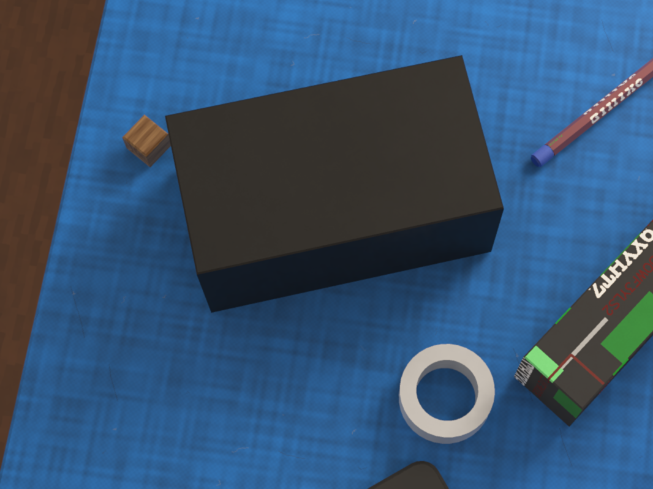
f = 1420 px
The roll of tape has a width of 49 millimetres.
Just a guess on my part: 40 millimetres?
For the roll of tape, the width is 49 millimetres.
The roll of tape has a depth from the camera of 736 millimetres.
